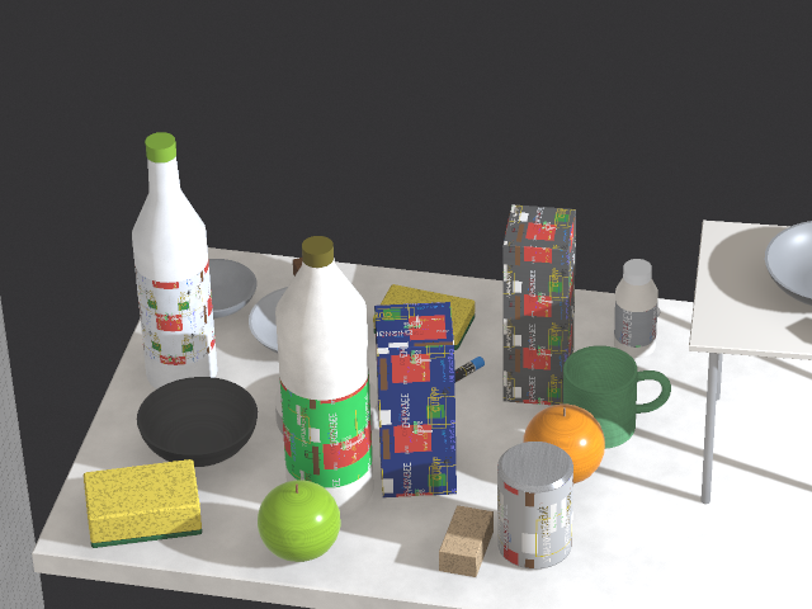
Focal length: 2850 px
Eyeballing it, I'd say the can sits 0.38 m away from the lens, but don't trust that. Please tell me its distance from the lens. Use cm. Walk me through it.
True size ≈ 12.6 cm
Edge pixels: (535, 442), (535, 569)
Apparent size = 569 − 442 = 127 px
Depth = focal length × true size / apparent size = 2850 × 12.6 / 127 = 282.8 cm
